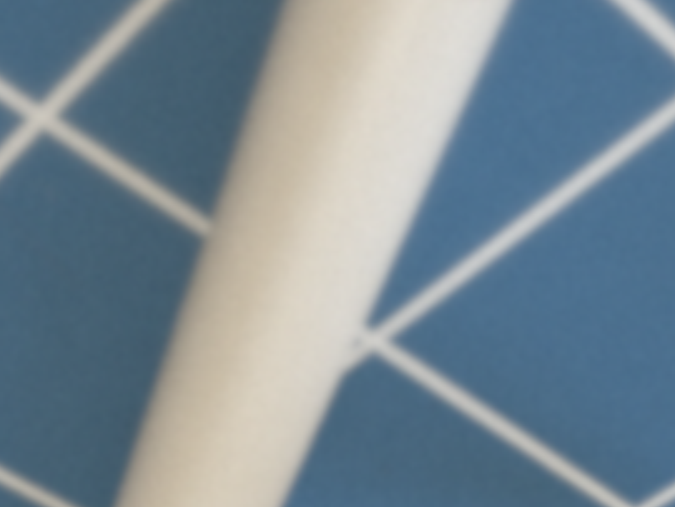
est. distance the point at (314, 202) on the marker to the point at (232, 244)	0.3 inches
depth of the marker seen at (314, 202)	3 inches
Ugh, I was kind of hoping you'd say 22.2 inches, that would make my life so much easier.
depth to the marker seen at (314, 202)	3 inches
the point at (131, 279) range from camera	3.7 inches
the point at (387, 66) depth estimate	2.8 inches
